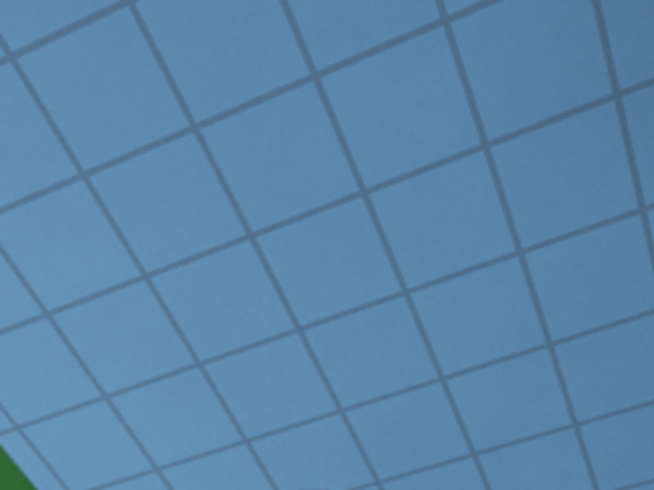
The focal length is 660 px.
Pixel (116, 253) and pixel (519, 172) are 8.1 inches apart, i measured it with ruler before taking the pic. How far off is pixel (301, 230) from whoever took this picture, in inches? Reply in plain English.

It's 13.1 inches away.

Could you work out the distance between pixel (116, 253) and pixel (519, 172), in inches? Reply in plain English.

The stated value is 8.1 inches.

